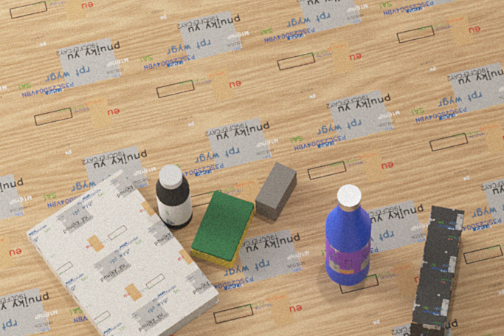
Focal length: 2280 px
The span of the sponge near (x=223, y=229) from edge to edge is 0.06 m.
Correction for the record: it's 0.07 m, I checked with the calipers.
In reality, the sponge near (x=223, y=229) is 0.07 m wide.
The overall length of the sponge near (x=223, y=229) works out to 0.11 m.
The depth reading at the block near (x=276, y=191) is 3.51 m.
